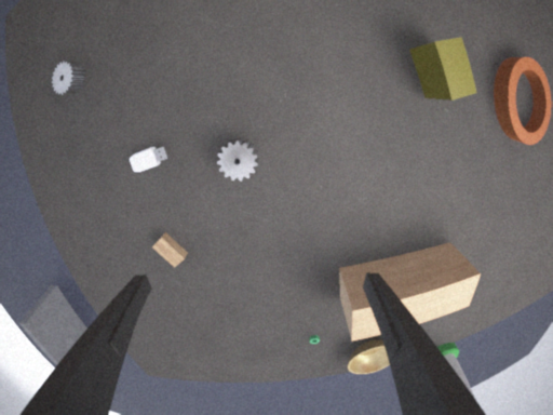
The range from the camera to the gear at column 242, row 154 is 201 mm.
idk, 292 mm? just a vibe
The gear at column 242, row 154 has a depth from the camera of 201 mm.
